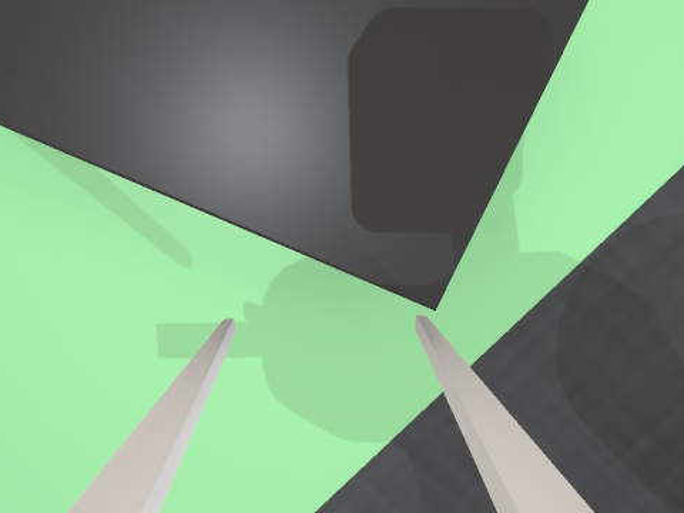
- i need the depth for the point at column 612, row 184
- 153 mm
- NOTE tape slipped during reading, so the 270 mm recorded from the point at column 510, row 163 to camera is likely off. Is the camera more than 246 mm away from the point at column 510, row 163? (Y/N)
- N
